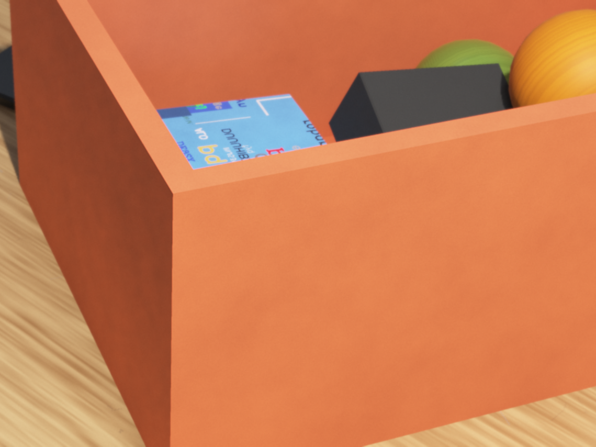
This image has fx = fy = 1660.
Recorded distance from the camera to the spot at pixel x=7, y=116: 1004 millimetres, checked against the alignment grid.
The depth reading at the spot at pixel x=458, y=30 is 993 millimetres.
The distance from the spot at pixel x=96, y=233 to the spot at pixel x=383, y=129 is 154 millimetres.
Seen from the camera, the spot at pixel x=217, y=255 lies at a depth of 686 millimetres.
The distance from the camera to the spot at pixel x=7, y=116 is 1004 millimetres.
